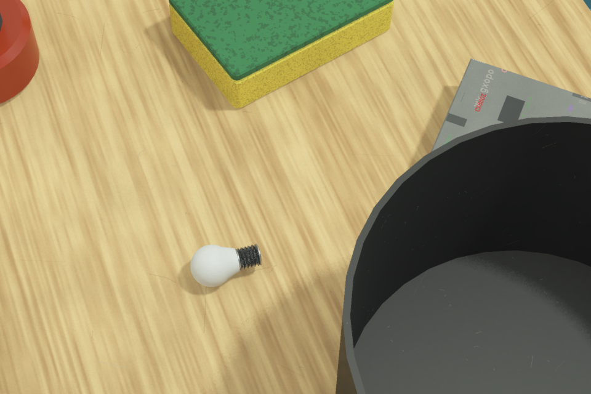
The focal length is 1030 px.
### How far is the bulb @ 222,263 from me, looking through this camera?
Approx. 0.52 meters.

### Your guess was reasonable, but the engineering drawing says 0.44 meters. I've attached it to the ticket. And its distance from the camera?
0.44 meters.

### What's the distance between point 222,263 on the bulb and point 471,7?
Approx. 0.206 meters.

